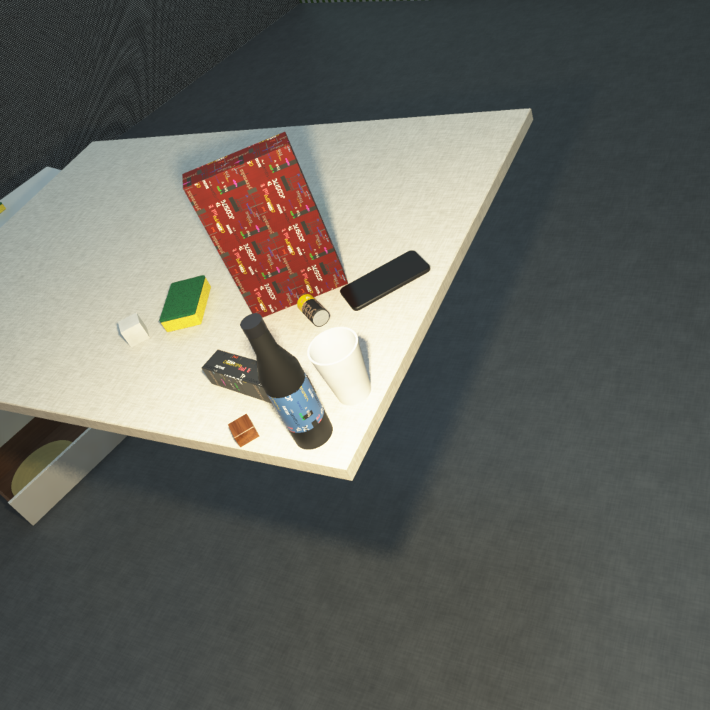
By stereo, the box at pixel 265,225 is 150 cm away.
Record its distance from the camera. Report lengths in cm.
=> 150 cm
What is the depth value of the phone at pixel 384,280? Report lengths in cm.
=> about 158.1 cm
